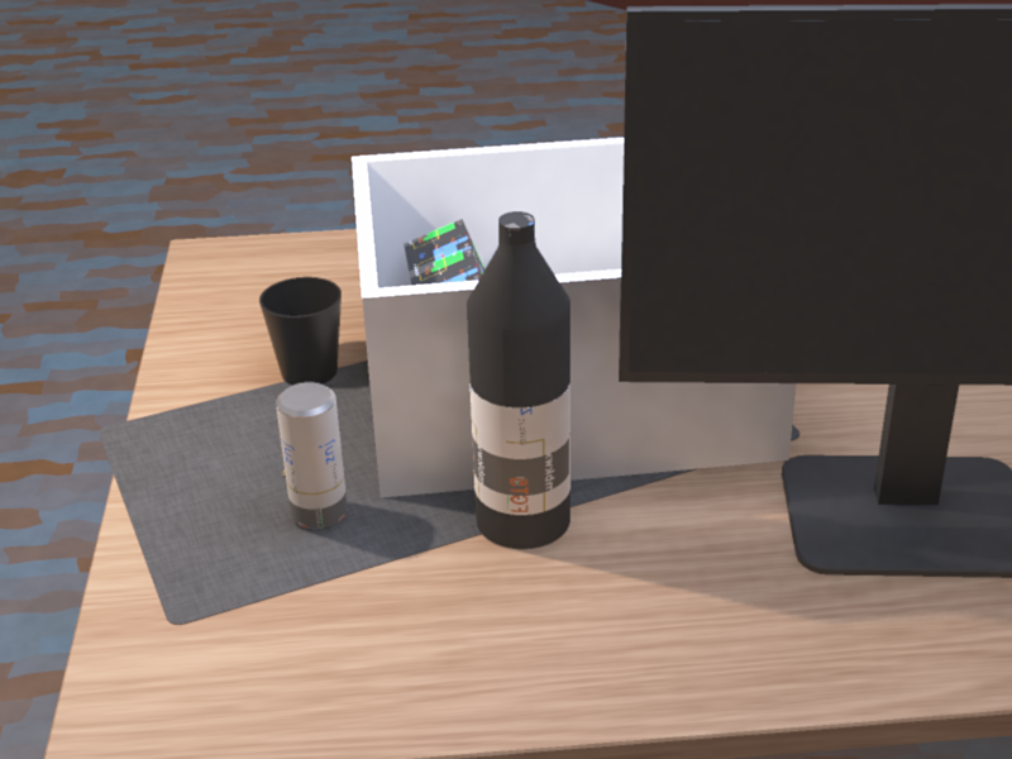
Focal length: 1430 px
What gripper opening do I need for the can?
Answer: 5 cm
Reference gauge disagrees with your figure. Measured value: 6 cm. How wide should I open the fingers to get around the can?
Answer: 6 cm
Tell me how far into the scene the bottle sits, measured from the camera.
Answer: 139 cm
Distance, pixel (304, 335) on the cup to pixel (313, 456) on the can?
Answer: 28 cm
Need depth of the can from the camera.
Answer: 148 cm
